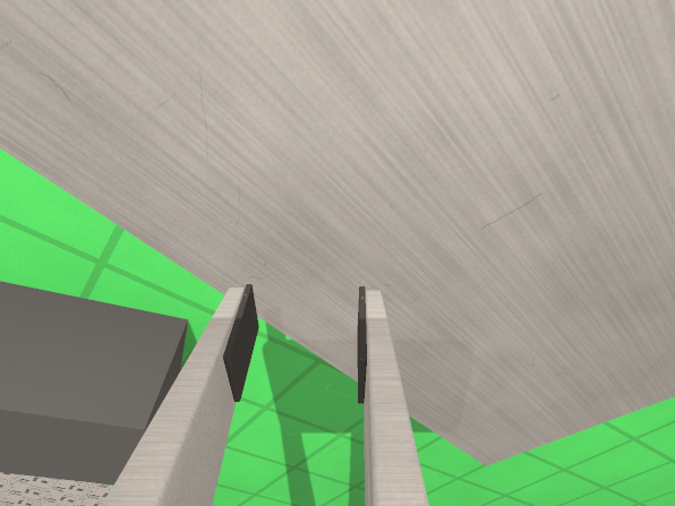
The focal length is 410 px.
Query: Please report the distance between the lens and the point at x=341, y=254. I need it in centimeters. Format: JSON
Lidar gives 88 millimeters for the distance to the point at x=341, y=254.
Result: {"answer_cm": 8.8}
